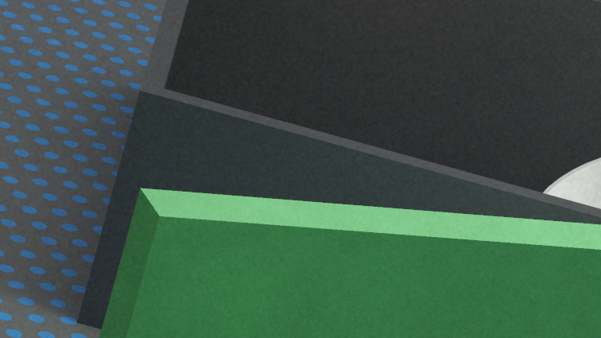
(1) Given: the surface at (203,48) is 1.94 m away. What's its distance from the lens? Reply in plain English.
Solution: The camera is 1.94 m from the surface at (203,48).
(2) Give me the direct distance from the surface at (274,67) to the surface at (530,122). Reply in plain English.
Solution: Straight line: 0.14 m.
